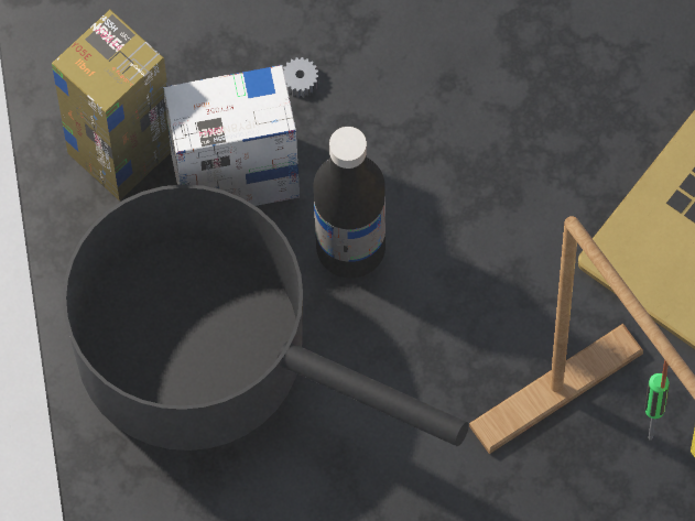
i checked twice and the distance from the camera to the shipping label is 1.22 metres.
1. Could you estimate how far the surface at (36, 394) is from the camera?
The camera is 4.89 metres from the surface at (36, 394).
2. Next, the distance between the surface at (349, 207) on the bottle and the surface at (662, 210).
Estimated: 0.31 metres.
